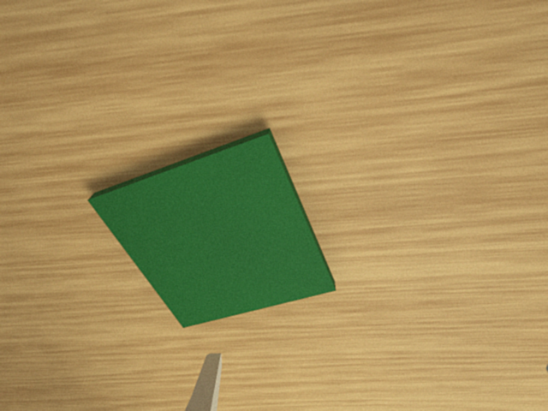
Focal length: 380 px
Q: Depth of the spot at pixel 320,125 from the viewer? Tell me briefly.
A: 18.4 centimeters.
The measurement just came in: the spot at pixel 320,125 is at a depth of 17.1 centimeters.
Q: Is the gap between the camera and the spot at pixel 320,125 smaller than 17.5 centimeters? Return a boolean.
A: True
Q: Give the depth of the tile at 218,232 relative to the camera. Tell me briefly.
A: It's 19.6 centimeters away.
